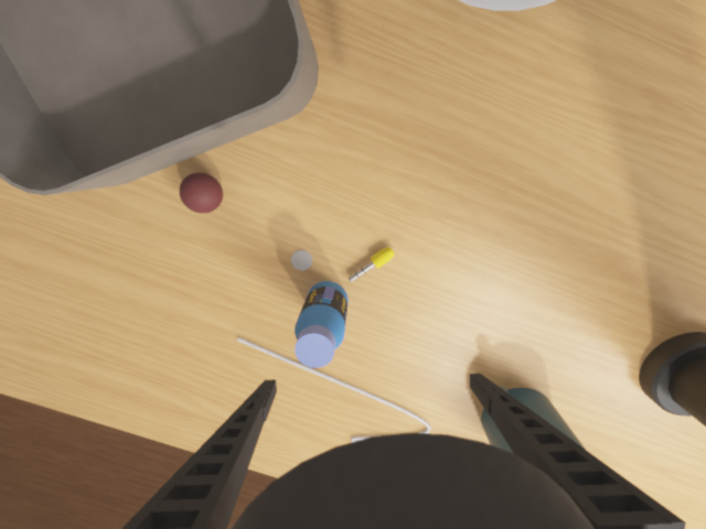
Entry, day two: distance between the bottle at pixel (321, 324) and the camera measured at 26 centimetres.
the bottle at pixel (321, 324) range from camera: 26 centimetres
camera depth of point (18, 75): 28 centimetres
